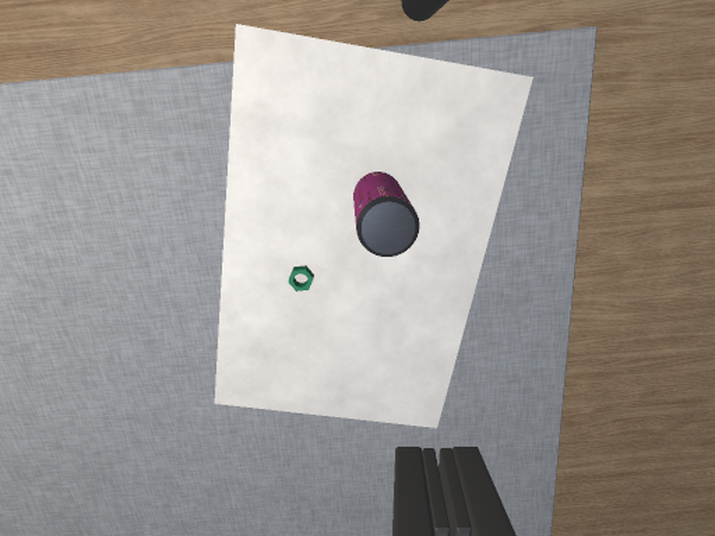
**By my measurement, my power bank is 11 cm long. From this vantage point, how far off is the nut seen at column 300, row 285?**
about 53 cm

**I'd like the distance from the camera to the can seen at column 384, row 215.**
about 37 cm

